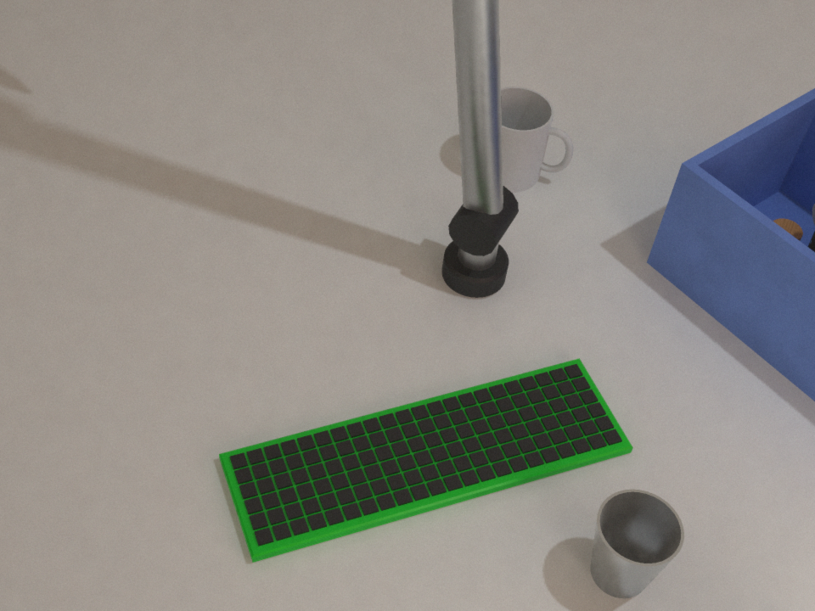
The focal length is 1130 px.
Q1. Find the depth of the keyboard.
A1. 1212 millimeters from the camera.

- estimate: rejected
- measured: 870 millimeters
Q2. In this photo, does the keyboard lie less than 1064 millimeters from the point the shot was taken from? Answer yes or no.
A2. yes

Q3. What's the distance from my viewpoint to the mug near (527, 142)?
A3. The camera is 1035 millimeters from the mug near (527, 142).

